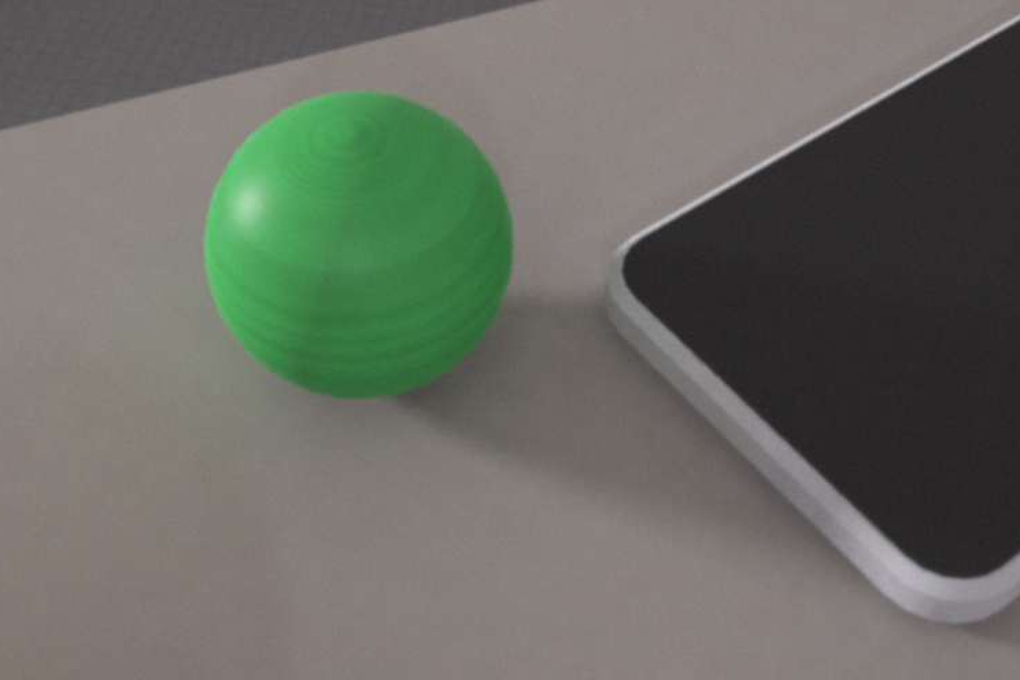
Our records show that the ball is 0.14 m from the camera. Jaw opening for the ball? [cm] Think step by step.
Distance ≈ 14.0 cm (your figure)
Edge pixels: (204, 244), (512, 244)
Size in the image = 512 - 204 = 308 px
Focal length ≈ 1530 px
Actual size = distance * size in the image / focal length = 14.0 * 308 / 1530 = 2.8 cm
